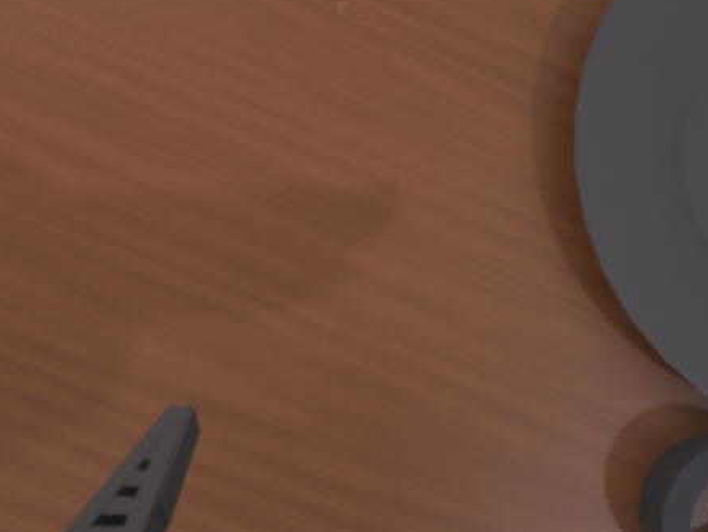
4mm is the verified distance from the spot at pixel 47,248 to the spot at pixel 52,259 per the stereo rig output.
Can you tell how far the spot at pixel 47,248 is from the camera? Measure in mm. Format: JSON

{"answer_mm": 239}

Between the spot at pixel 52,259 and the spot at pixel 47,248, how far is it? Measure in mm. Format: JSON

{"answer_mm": 4}

